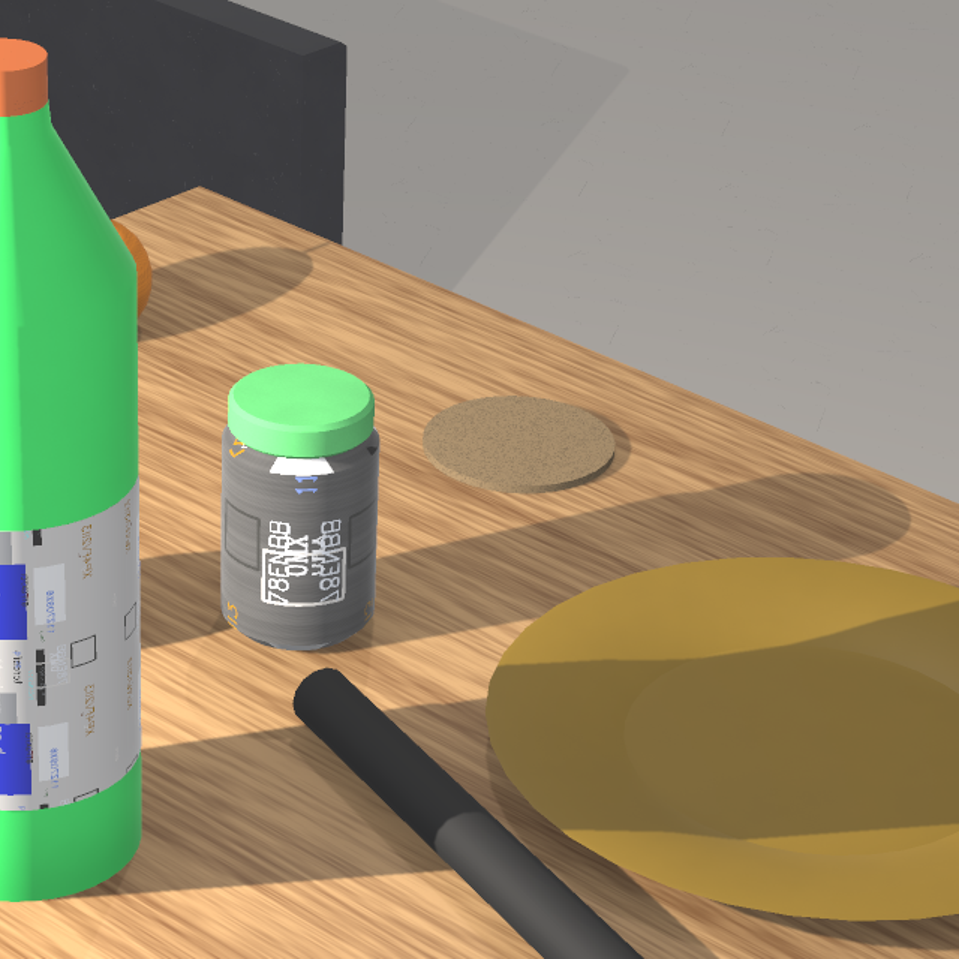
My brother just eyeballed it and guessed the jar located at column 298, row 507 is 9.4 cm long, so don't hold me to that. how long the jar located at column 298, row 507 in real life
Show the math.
Distance ≈ 133.6 cm
Edge pixels: (298, 649), (301, 365)
Apparent span = √((301 − 298)² + (649 − 365)²) = 284 px
Focal length ≈ 3260 px
Real span = distance × apparent span / focal length = 133.6 × 284 / 3260 = 11.6 cm
